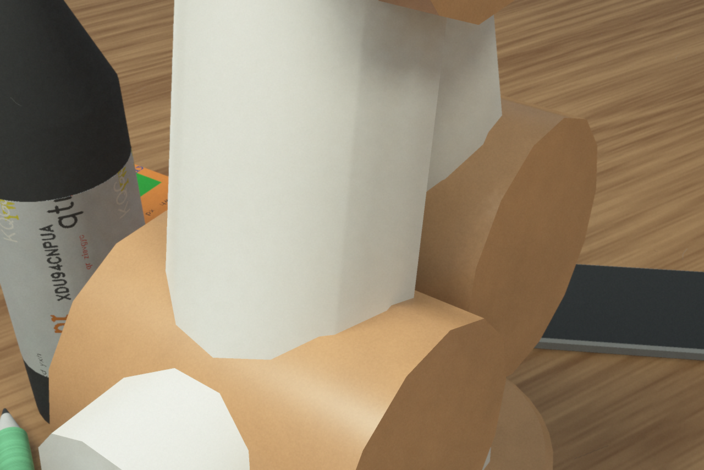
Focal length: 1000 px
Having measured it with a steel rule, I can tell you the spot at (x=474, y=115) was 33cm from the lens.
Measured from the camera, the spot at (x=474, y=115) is 33cm away.
